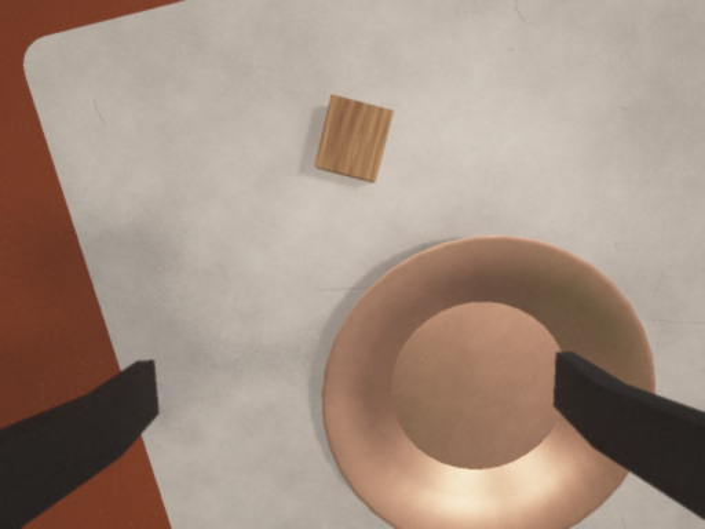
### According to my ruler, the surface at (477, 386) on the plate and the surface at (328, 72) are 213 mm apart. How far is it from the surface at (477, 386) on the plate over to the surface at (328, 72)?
213 mm

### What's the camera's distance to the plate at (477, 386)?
299 mm

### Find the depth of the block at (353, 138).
252 mm

